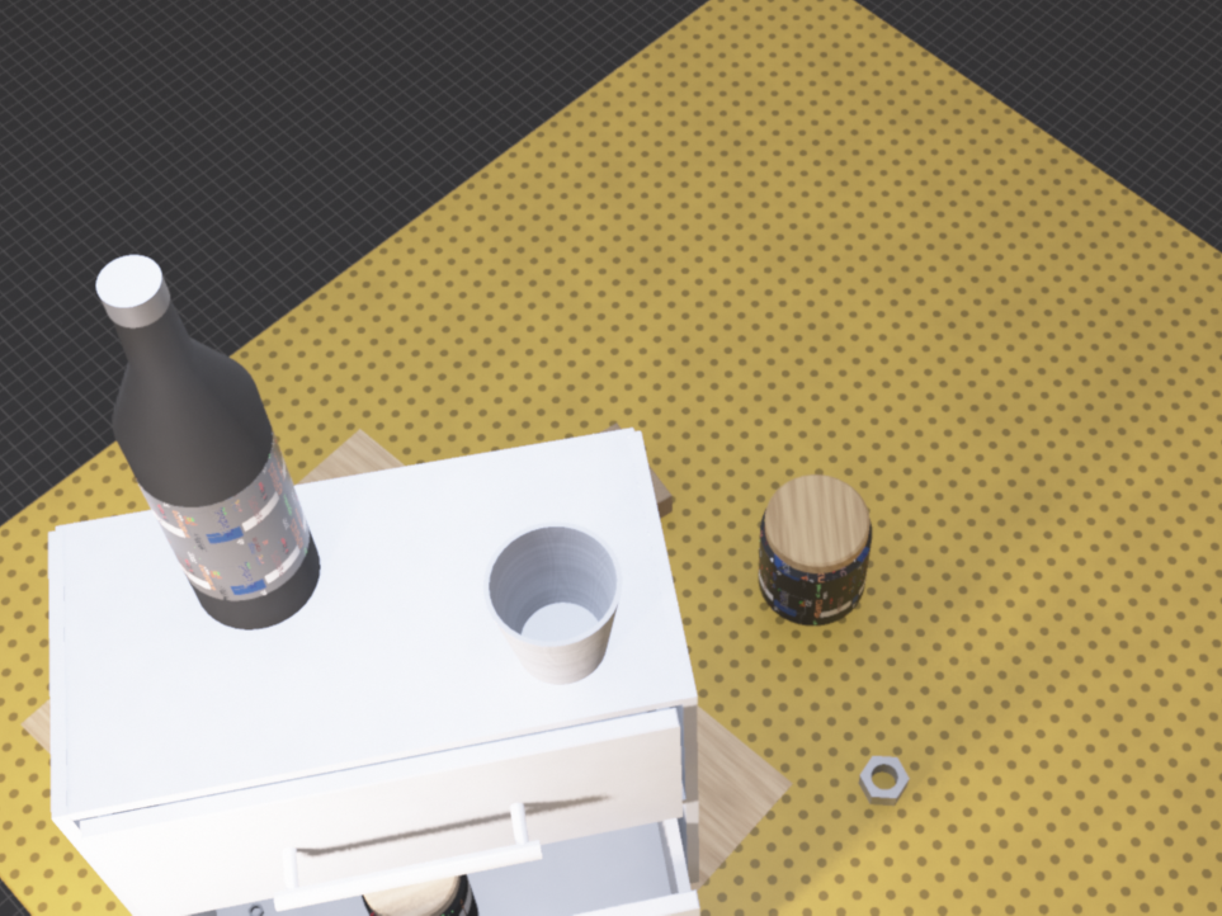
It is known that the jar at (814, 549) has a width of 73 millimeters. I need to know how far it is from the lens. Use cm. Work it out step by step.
True size = 7.3 cm (as stated)
Edges: (759, 542), (868, 558)
Size in pixels = sqrt((868 - 759)^2 + (558 - 542)^2) = 110 px
Focal length ≈ 1870 px
Depth = focal length * true size / size in pixels = 1870 * 7.3 / 110 = 124.1 cm
